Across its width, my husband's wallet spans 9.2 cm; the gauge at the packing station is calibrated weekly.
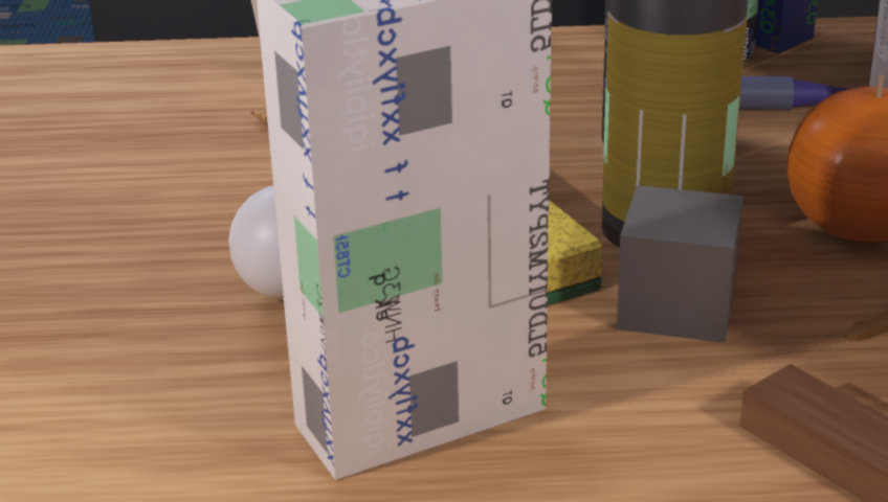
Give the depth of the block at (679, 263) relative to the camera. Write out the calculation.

True size ≈ 4.8 cm
Opposite edges: (619, 257), (737, 269)
Apparent size = √((737 - 619)² + (269 - 257)²) = 119 px
Focal length ≈ 1490 px
Distance from the camera = focal length · true size / apparent size = 1490 · 4.8 / 119 = 60.1 cm
